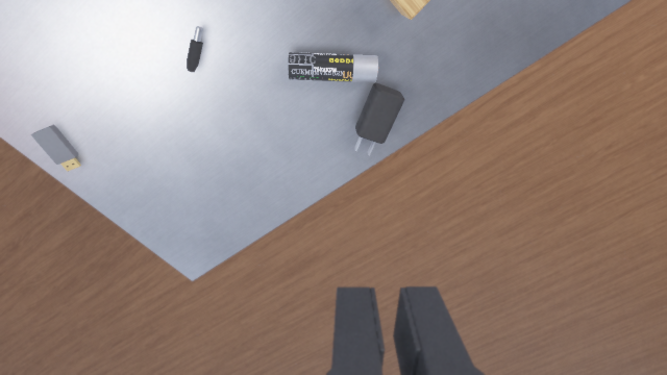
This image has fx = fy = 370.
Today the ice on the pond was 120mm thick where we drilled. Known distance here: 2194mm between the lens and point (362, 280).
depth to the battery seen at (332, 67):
392mm
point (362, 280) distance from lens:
2194mm
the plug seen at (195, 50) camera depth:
393mm
